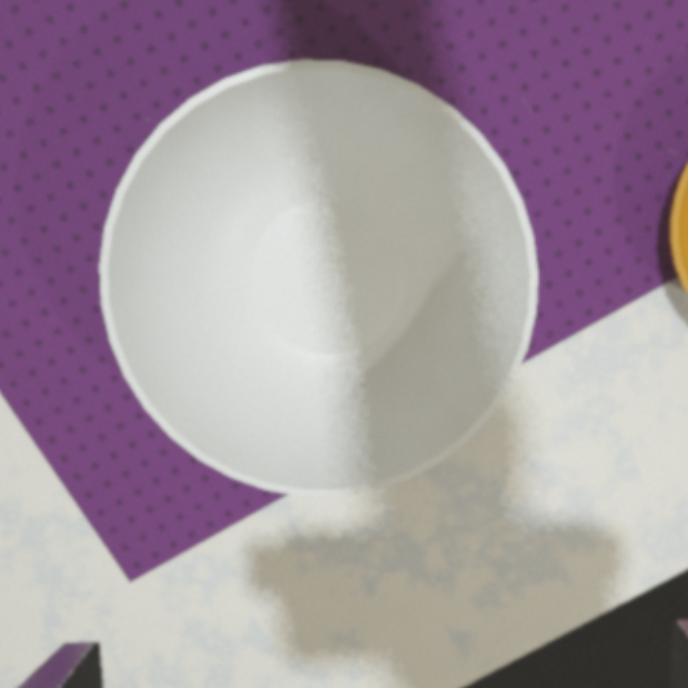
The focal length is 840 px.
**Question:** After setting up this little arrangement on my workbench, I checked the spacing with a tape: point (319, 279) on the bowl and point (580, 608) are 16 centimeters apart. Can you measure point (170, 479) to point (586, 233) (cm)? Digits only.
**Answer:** 17.3

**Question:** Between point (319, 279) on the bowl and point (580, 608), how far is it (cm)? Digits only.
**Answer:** 16

